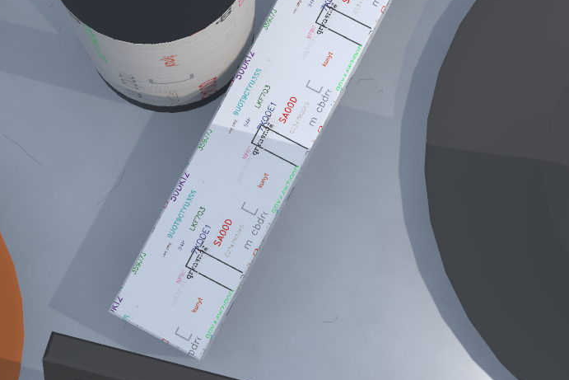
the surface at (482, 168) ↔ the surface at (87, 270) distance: 16 cm
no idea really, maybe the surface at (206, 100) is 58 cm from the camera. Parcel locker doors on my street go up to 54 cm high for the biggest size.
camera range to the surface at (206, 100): 54 cm
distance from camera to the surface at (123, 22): 40 cm
